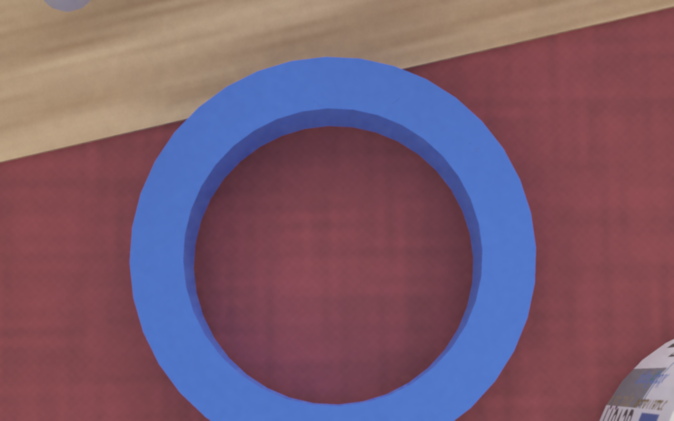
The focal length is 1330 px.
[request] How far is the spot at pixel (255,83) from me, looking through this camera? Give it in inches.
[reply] 13.5
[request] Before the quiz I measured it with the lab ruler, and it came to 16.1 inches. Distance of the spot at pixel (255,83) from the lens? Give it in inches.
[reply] 16.1
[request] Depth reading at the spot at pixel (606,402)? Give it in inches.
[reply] 16.8
